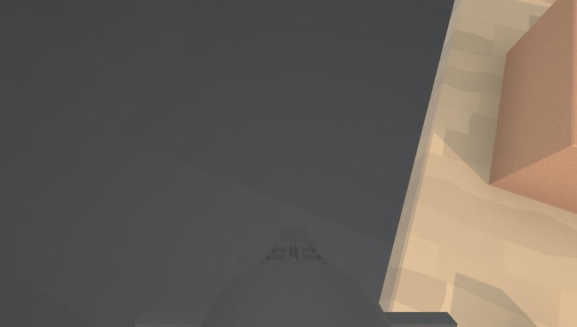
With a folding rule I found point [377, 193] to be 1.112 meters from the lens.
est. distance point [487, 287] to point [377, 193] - 0.922 meters
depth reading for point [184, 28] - 1.527 meters
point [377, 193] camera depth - 1.112 meters
